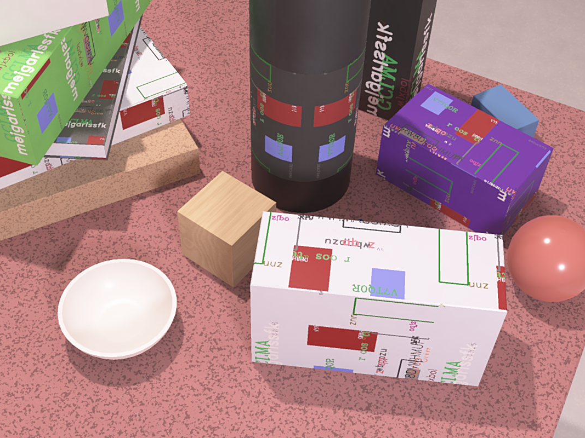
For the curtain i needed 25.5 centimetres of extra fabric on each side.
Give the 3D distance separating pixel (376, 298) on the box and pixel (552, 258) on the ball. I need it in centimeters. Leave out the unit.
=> 15.8
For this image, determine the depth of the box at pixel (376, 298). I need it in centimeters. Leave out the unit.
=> 56.4
